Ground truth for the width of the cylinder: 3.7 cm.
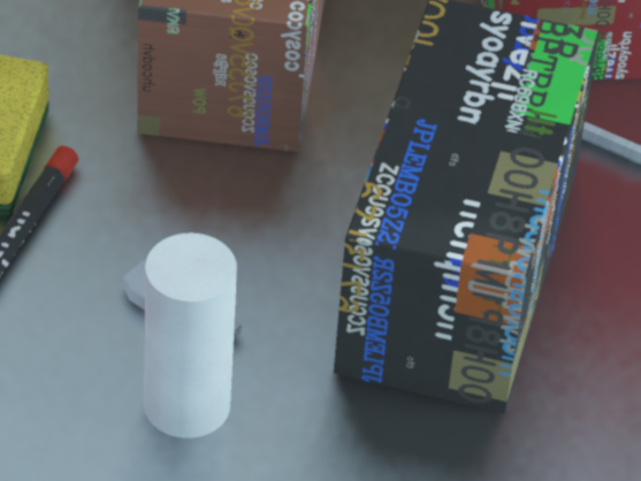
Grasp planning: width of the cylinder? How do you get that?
True span ~ 3.7 cm, as given
Answer: 3.7 cm
